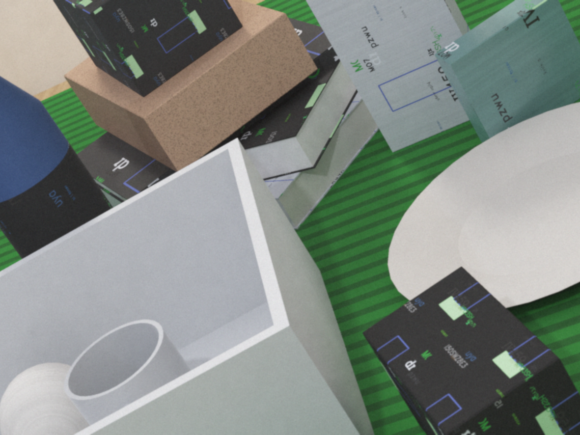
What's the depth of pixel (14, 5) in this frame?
About 144.3 in
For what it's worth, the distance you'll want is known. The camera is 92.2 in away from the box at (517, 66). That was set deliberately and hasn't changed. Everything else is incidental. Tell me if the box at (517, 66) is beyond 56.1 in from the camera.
Yes
